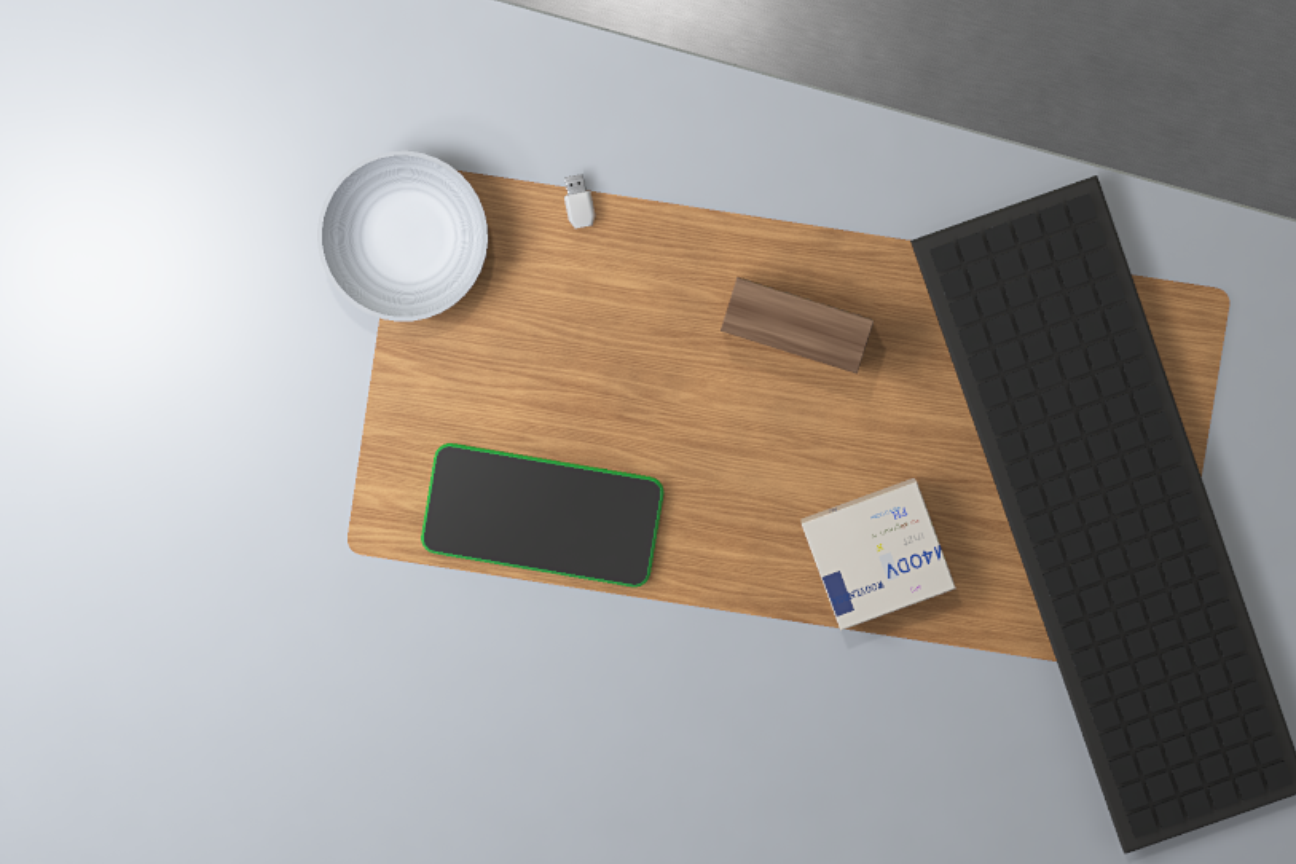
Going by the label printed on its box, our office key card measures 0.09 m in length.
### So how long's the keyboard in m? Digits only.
0.43

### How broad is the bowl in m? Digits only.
0.11

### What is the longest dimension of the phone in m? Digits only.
0.15

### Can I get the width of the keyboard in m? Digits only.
0.13

